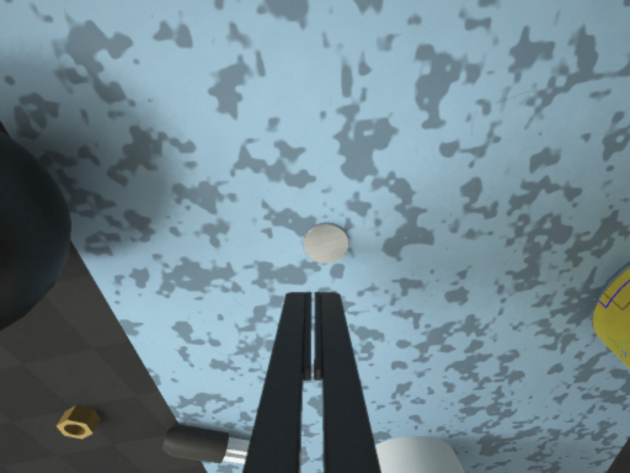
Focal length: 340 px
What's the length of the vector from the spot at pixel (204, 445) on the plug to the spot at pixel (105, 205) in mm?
144
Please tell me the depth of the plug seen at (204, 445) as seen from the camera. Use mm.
187
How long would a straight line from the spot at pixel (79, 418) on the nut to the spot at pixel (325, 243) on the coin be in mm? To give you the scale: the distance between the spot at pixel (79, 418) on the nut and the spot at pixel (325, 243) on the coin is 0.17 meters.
170
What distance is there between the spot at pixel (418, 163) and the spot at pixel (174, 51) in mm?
86
